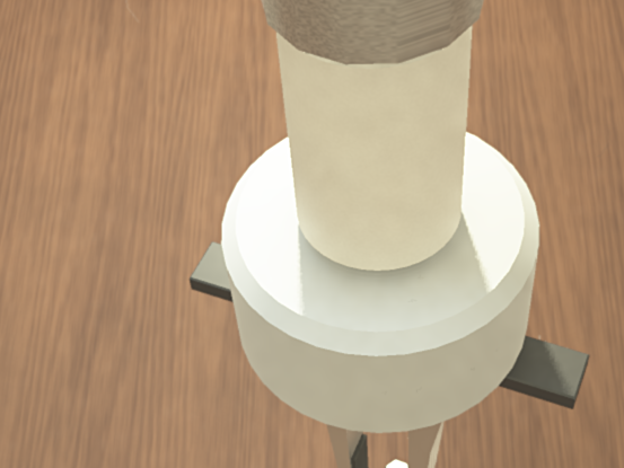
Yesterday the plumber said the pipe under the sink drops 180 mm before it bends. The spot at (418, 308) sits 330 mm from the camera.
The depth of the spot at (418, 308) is 330 mm.
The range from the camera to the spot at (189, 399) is 733 mm.
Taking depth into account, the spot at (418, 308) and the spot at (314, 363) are 36 mm apart.
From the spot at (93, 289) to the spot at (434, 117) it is 515 mm.
